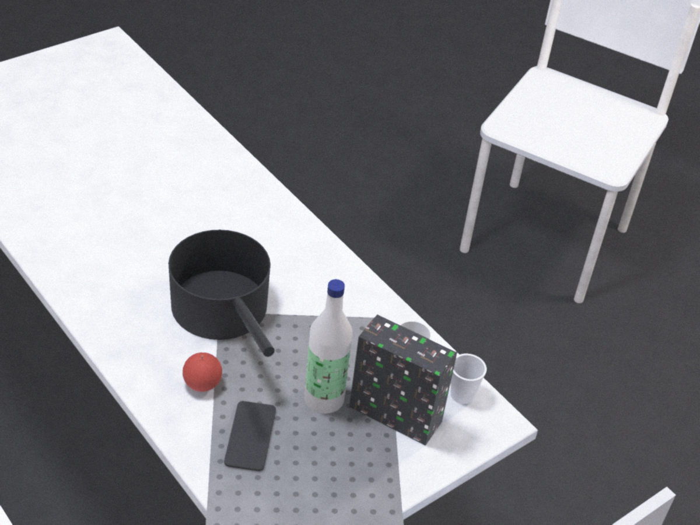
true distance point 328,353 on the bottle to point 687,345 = 166 cm
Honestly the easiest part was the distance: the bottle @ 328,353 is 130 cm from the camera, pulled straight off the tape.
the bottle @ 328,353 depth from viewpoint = 130 cm
